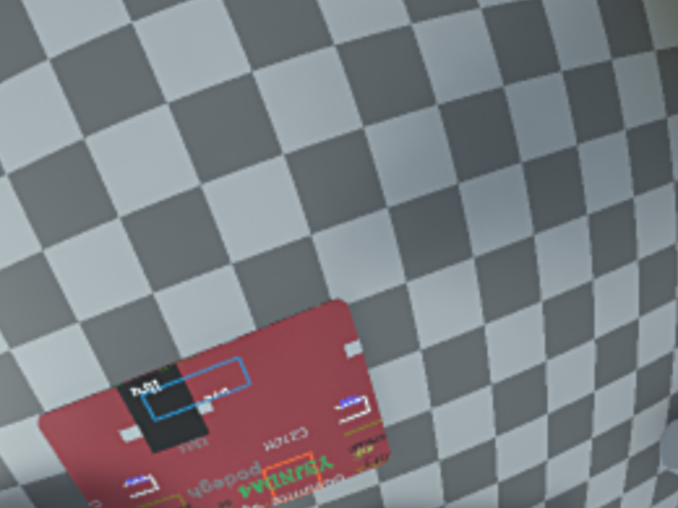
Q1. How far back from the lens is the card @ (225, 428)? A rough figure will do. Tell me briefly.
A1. The camera is separated from the card @ (225, 428) by 14 cm.

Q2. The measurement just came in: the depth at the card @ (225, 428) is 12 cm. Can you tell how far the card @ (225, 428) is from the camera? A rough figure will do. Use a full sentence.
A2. The camera sees the card @ (225, 428) at a depth of 12 cm.

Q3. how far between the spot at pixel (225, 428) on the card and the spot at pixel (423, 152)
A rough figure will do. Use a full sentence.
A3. From the spot at pixel (225, 428) on the card to the spot at pixel (423, 152) it is 8 cm.

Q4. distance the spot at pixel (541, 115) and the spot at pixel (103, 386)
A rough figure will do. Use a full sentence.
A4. In the real scene, the spot at pixel (541, 115) and the spot at pixel (103, 386) are separated by 12 cm, point to point.

